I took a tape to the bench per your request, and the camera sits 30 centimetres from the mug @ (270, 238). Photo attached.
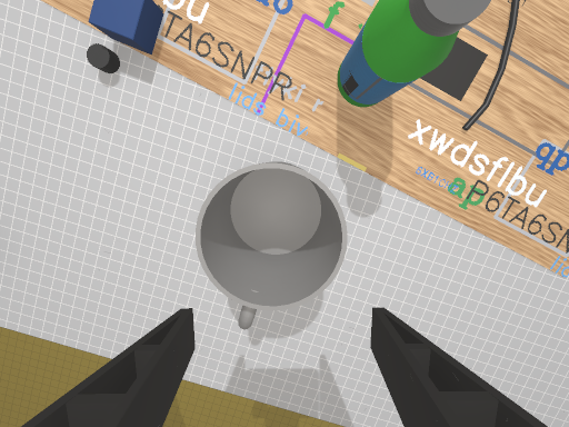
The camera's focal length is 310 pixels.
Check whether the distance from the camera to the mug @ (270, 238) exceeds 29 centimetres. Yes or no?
yes

